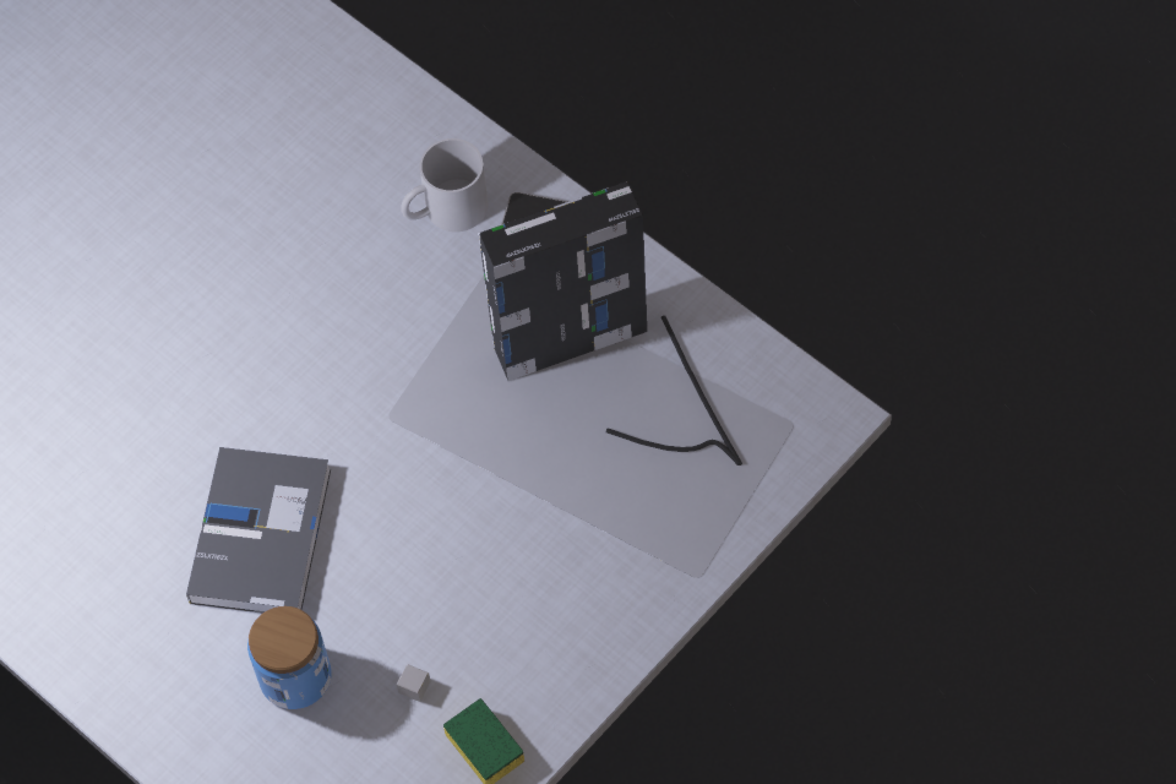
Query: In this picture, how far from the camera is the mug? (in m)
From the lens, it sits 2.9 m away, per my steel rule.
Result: 2.9
